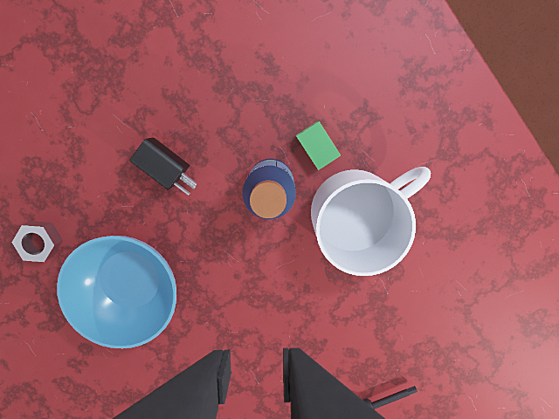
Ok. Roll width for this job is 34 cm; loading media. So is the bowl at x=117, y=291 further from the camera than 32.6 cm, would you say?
Yes.
